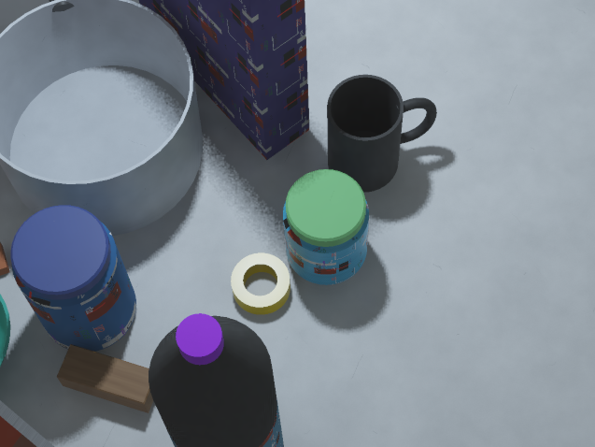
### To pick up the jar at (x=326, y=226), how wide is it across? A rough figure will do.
~7 centimetres

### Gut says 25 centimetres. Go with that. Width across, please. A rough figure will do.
~7 centimetres

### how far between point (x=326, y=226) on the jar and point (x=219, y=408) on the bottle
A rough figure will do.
~27 centimetres

